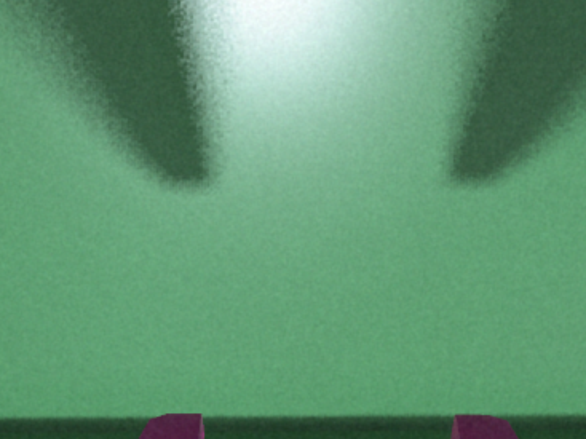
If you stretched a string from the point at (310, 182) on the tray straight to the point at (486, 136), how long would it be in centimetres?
around 2.6 cm

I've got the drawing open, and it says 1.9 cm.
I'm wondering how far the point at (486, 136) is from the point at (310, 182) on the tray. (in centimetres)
1.9 cm

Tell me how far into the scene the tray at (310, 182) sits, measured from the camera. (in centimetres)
around 10.4 cm

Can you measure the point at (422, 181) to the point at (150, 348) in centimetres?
around 4.2 cm

